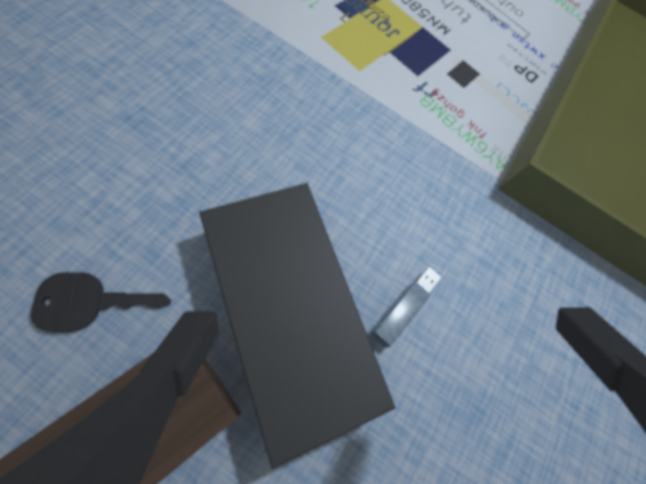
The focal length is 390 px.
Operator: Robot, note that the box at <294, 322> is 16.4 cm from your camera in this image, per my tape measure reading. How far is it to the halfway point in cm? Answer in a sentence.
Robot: Going by the figure you gave, it's 8.2 cm.
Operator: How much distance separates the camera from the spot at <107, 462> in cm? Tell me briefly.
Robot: 6.4 cm from the camera.
